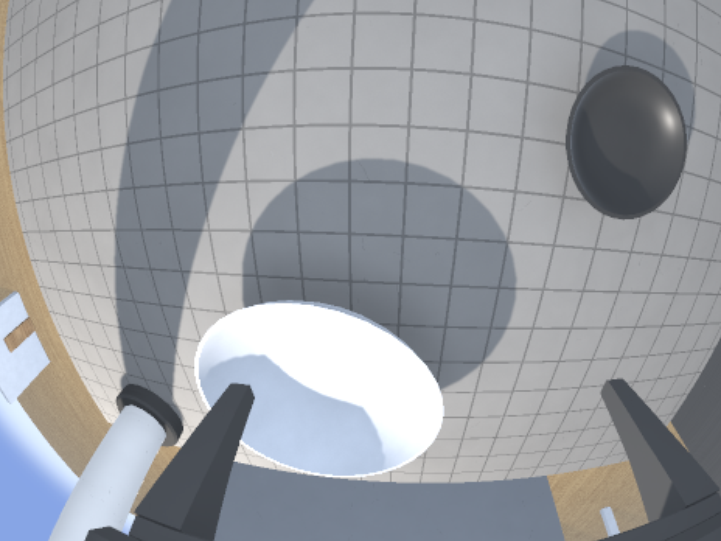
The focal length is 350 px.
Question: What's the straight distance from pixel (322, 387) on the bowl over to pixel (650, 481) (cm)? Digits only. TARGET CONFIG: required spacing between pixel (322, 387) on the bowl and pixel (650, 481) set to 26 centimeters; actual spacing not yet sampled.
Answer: 25

